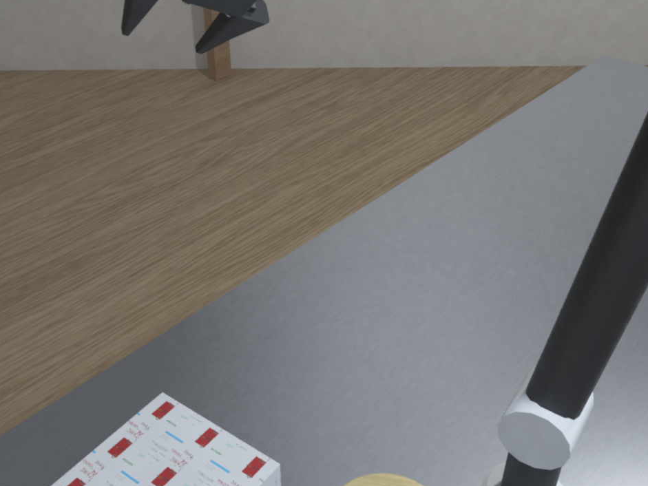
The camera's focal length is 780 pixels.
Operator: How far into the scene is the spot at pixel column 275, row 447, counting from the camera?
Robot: 71.9 centimetres
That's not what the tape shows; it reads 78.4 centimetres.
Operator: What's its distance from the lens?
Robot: 78.4 centimetres
